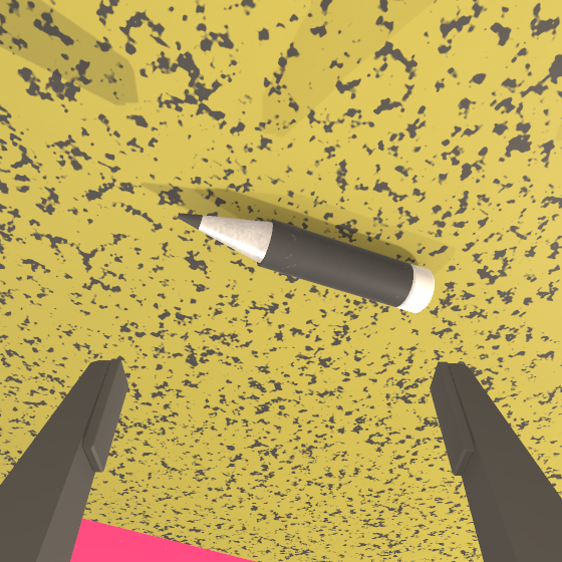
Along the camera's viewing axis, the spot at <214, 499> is 0.321 meters out.
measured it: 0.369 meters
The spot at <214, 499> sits 0.369 meters from the camera.
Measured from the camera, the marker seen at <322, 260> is 0.197 meters away.
